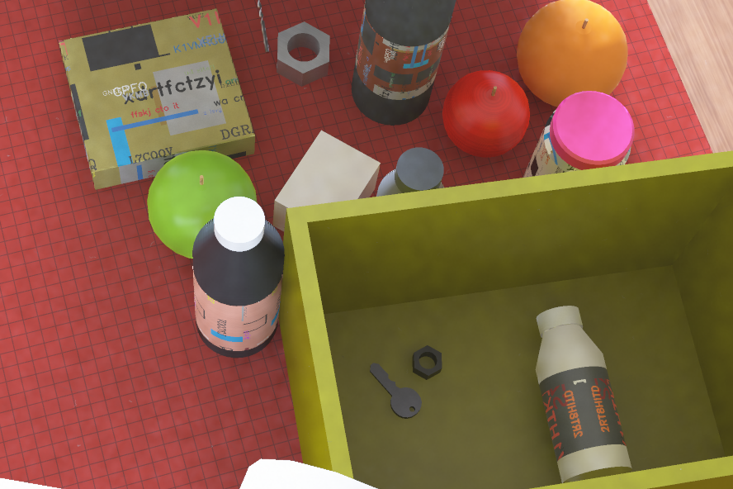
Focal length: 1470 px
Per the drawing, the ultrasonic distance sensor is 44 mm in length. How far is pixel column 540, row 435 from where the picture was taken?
1013 mm.
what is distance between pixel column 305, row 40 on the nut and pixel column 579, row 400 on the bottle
344 mm.
